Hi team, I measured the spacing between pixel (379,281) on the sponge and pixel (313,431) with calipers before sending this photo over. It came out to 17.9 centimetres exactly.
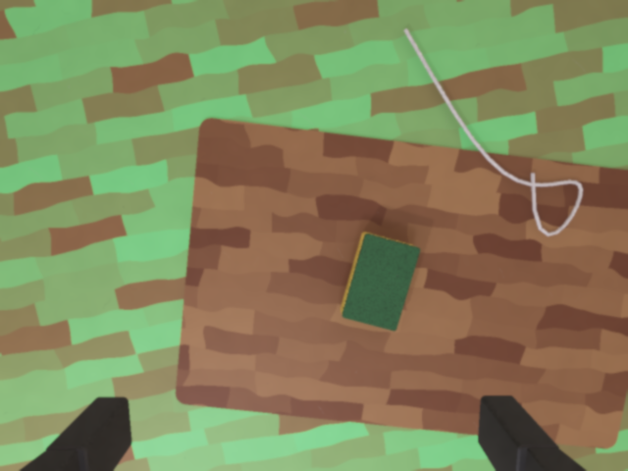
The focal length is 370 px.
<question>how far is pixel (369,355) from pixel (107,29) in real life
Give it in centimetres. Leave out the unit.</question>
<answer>40.8</answer>
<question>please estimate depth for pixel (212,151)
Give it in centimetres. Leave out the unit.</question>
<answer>36.5</answer>
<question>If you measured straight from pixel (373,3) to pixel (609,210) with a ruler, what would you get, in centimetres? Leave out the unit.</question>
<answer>31.1</answer>
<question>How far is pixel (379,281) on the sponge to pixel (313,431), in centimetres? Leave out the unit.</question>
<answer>17.9</answer>
